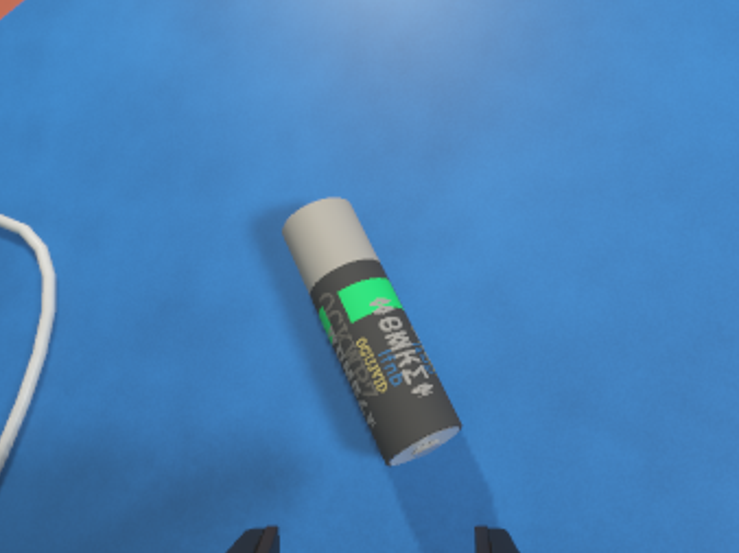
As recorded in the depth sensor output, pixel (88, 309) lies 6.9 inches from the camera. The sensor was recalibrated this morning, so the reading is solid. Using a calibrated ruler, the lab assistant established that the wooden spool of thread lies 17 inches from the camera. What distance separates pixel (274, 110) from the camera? 6.8 inches
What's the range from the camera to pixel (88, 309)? 6.9 inches
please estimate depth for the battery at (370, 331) 5.3 inches
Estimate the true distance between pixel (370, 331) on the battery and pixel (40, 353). 3.3 inches
